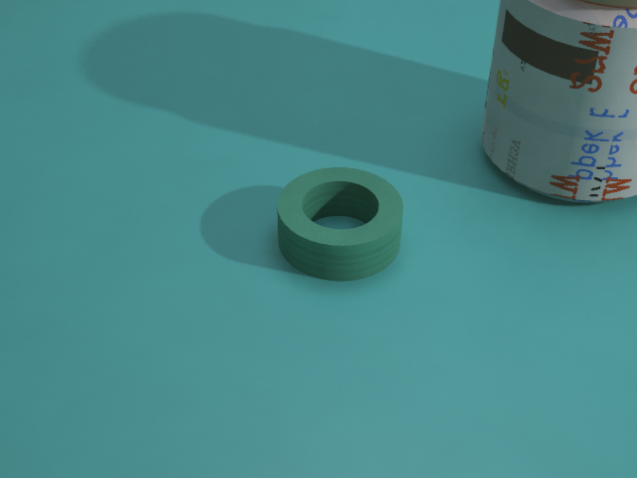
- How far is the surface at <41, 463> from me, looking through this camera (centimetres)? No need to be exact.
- Looks like 32 centimetres.
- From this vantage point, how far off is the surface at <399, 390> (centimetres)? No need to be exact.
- About 35 centimetres.
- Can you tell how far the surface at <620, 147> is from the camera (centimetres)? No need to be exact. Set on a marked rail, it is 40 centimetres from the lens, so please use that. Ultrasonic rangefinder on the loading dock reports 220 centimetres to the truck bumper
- It's 40 centimetres.
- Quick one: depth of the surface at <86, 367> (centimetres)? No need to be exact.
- 35 centimetres from the camera.
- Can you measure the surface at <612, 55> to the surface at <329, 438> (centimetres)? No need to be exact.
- 18 centimetres
